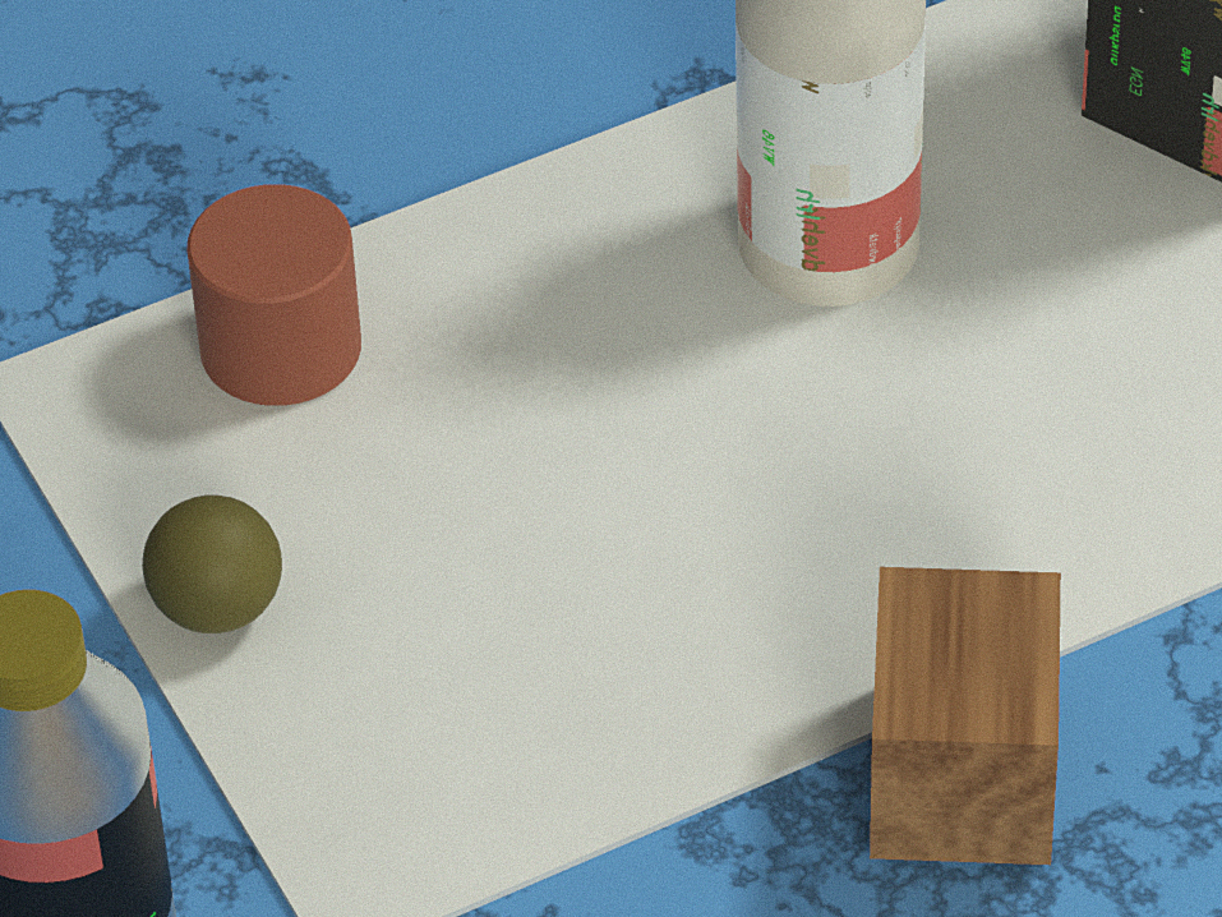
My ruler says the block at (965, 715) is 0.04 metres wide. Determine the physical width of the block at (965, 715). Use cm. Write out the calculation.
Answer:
Real size ≈ 4.0 cm, as given
There's nothing to calculate: the width is 4.0 cm.
